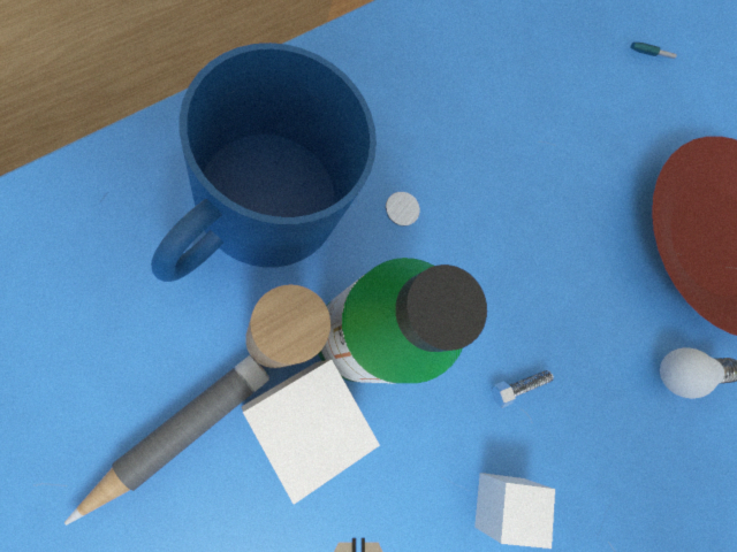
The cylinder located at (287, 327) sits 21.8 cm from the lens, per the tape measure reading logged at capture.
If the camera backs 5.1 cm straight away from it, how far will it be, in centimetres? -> 26.9 cm
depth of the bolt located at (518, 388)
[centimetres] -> 32.4 cm
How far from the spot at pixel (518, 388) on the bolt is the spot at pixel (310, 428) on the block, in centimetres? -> 14.8 cm
